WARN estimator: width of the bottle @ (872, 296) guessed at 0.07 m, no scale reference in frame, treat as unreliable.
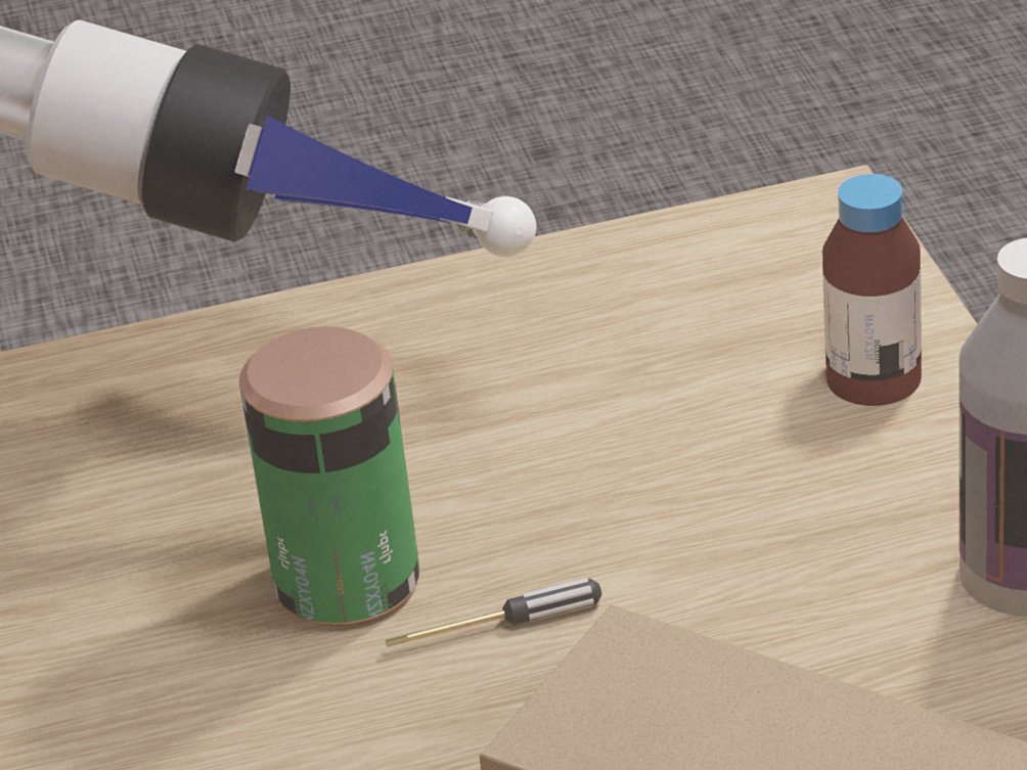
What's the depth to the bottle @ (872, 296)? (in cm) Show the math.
True size ≈ 4.5 cm
Opposite edges: (824, 290), (920, 288)
Size in the image = √((920 - 824)² + (290 - 288)²) = 96 px
Focal length ≈ 3150 px
Distance from the camera = focal length × true size / size in the image = 3150 × 4.5 / 96 = 147.7 cm
